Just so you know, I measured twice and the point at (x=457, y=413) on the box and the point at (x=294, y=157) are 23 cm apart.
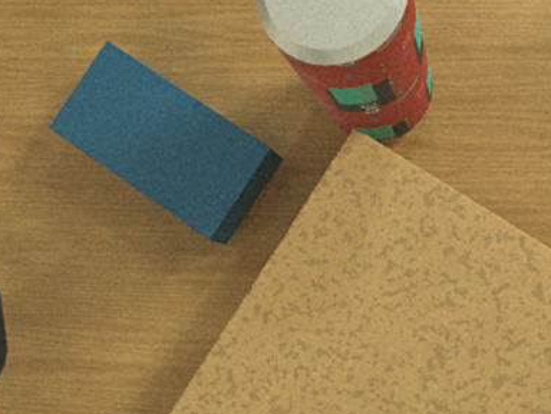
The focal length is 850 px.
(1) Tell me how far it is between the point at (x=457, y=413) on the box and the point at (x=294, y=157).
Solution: 23 cm
